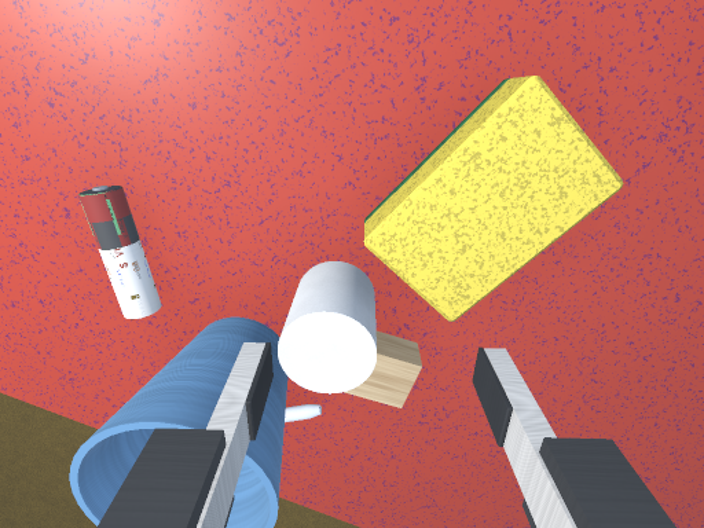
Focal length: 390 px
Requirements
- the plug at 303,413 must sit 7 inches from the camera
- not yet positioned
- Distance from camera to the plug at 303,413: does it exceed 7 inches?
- yes
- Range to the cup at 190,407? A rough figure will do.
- The z-distance from the camera to the cup at 190,407 is 6 inches.
